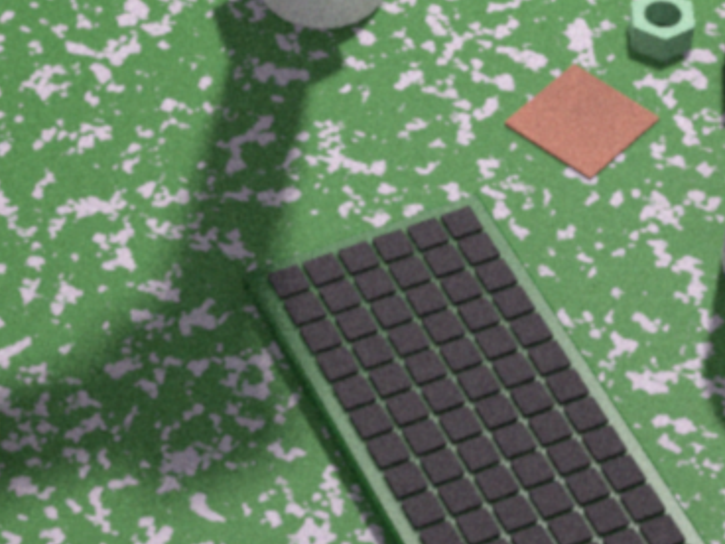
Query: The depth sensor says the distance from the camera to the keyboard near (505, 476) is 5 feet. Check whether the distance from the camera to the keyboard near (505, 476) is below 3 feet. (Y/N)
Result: N
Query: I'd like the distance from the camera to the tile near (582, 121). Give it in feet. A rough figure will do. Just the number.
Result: 6
